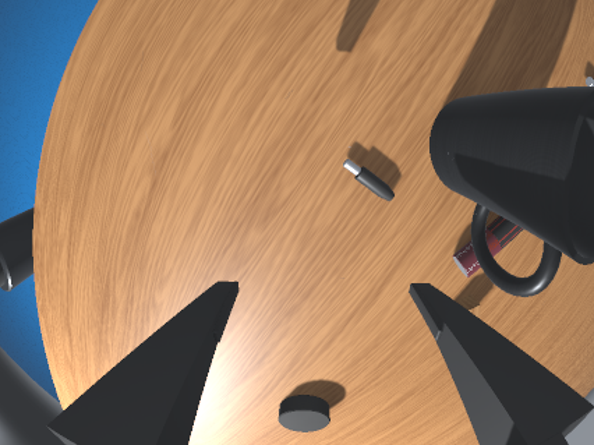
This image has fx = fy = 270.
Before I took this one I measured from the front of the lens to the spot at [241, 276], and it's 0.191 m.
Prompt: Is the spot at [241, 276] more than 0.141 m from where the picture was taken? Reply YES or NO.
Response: YES

